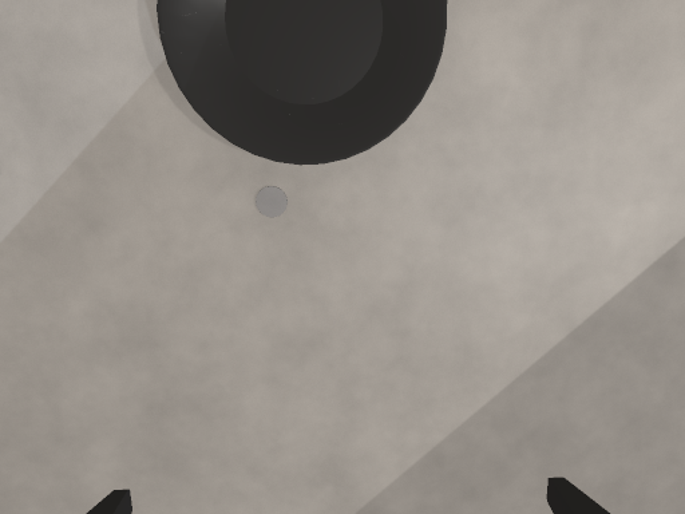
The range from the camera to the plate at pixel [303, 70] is 37.6 cm.
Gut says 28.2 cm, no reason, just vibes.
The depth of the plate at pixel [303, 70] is 37.6 cm.
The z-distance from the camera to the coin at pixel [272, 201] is 40.2 cm.
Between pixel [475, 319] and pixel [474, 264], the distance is 4.7 cm.
